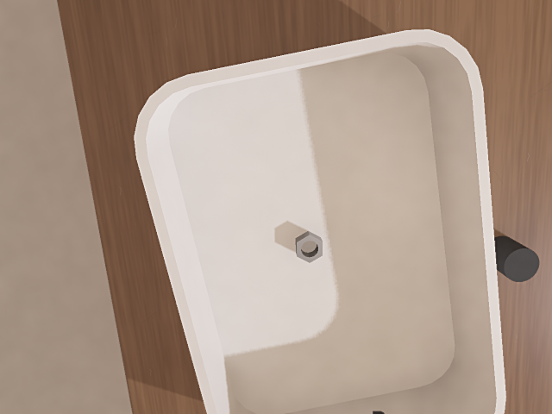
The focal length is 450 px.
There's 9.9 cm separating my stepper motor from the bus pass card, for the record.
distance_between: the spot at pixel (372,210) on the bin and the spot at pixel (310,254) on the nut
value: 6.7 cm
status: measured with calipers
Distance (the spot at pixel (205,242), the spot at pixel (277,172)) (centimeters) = 8.9
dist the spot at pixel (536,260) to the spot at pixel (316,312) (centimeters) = 19.4
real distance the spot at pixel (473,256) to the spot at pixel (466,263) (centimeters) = 2
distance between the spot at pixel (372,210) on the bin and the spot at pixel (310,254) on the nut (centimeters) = 6.7
